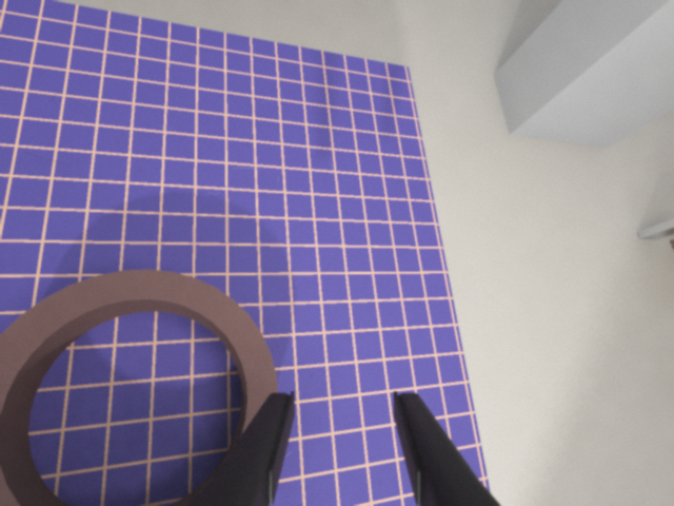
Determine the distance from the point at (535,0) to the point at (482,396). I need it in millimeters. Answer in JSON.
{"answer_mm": 1981}
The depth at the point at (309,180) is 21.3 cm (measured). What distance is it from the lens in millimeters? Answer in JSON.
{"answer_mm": 213}
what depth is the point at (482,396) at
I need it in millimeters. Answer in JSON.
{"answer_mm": 1154}
